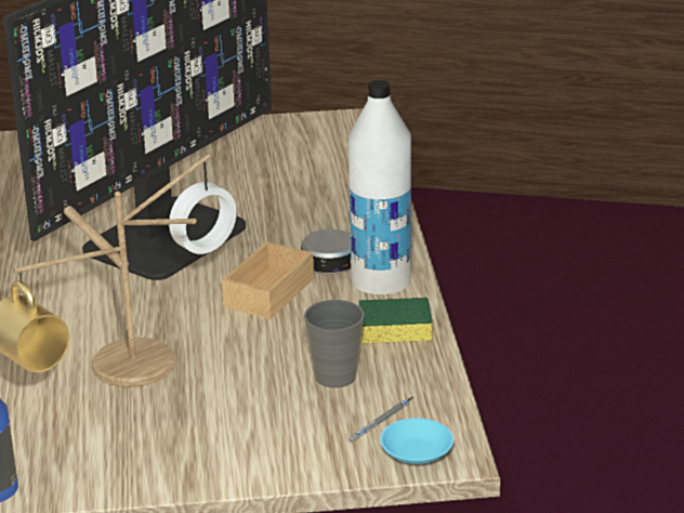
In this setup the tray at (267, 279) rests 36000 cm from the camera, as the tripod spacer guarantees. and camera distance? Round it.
That 36000 cm doesn't fit this picture. I'd estimate 251 cm.
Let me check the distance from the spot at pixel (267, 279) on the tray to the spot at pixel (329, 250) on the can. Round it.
Roughly 10 cm.
